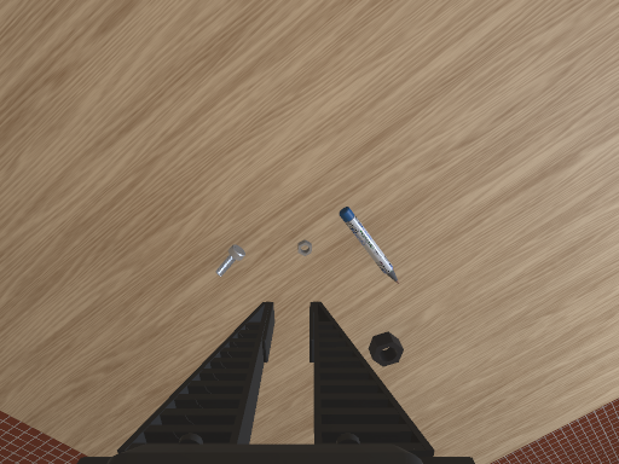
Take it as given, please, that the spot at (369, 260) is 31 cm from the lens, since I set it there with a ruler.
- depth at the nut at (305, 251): 29.5 cm
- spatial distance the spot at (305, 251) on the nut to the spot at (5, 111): 25.7 cm
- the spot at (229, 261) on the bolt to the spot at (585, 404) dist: 54.1 cm
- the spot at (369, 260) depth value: 31 cm
